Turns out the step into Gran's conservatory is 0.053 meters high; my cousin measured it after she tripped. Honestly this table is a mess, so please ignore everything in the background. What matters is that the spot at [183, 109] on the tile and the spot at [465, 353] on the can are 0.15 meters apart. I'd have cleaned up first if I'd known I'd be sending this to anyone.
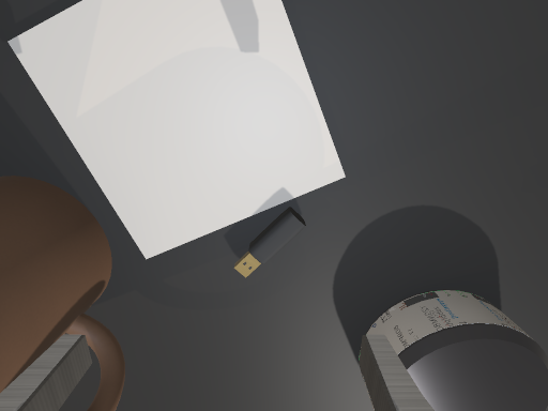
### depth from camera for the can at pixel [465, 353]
0.117 meters

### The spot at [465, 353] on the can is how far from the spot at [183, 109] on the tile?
0.15 meters

